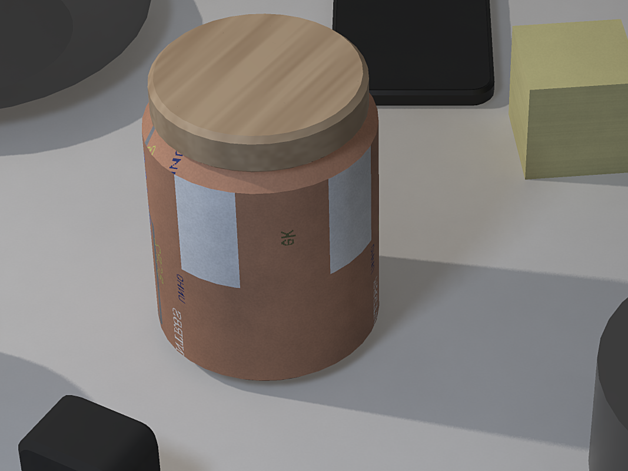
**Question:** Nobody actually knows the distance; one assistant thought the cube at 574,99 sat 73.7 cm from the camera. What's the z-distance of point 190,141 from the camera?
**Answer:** About 71.4 cm from the camera.

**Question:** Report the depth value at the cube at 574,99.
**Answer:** The camera is 84.1 cm from the cube at 574,99.

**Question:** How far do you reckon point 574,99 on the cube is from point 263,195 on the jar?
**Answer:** 17.6 cm

